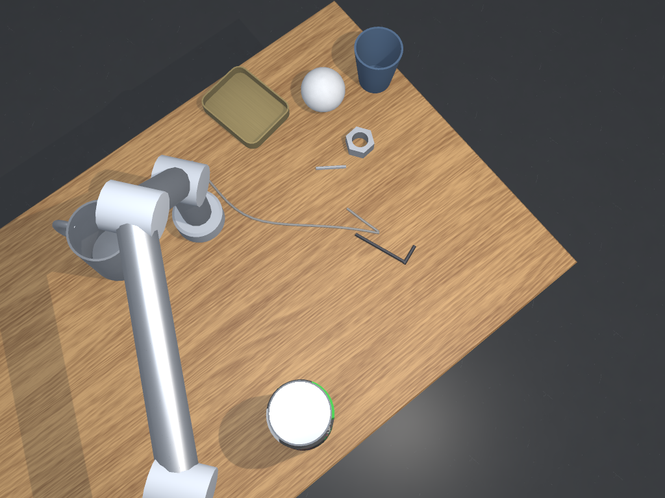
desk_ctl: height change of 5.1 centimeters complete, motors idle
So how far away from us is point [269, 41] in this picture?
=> 193.6 centimeters
